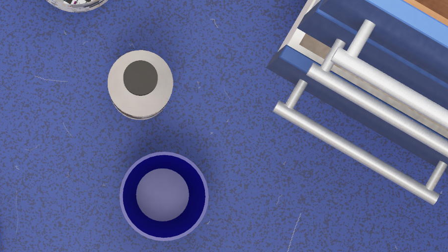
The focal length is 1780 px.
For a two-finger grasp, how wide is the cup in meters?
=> 0.08
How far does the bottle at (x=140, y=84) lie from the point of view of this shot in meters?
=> 1.54
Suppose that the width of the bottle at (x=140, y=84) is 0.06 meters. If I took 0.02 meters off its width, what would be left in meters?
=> 0.04
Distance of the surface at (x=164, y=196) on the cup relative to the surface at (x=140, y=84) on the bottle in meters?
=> 0.25
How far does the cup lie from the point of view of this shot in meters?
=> 1.8
